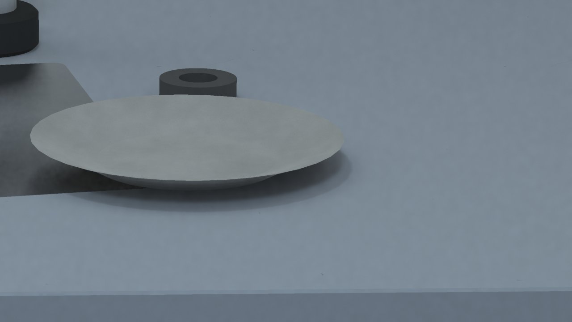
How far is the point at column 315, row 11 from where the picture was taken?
About 228cm
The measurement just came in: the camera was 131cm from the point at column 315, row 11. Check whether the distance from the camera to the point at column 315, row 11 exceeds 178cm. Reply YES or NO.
NO
